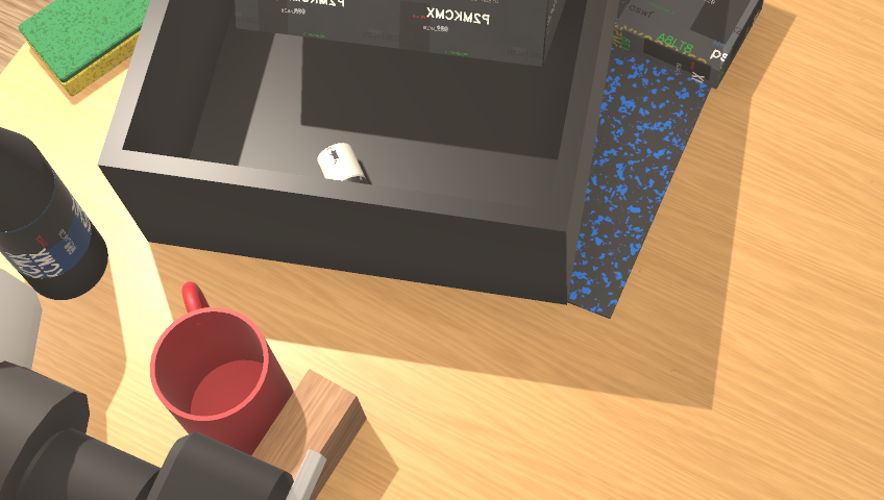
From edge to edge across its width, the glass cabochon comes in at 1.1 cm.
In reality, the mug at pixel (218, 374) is 8.9 cm wide.
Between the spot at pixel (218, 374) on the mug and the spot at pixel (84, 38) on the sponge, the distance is 28.1 cm.
